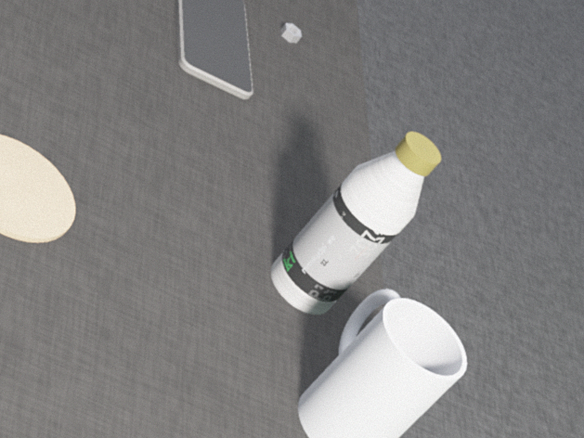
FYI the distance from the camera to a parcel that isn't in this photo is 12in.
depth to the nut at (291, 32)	57.7in.
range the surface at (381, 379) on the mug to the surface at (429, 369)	2.5in.
